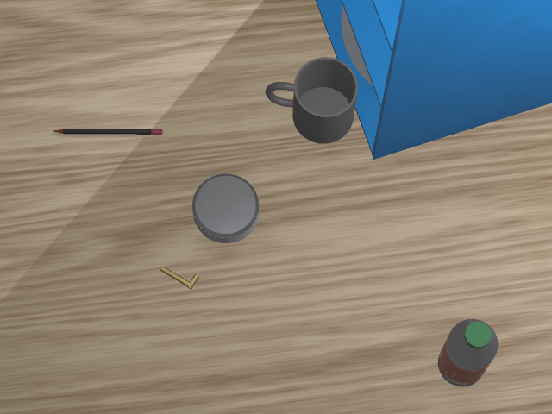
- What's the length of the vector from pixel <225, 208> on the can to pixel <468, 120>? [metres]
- approx 0.33 m
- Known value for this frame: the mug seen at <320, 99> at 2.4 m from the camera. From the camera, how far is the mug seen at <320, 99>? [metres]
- 2.4 m.
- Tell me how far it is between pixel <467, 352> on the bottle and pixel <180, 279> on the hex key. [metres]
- I get 0.42 m.
